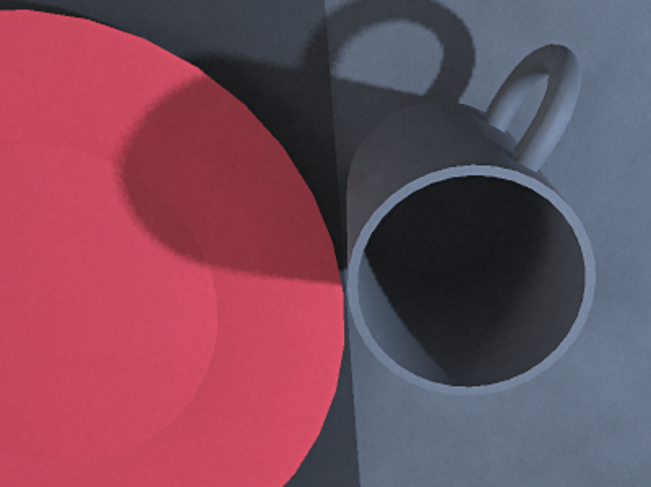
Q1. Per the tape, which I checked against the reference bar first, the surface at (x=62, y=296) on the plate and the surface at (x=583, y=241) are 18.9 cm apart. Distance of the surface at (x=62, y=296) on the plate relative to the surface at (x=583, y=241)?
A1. 18.9 cm

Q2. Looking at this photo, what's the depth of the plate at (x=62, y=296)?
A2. 32.1 cm

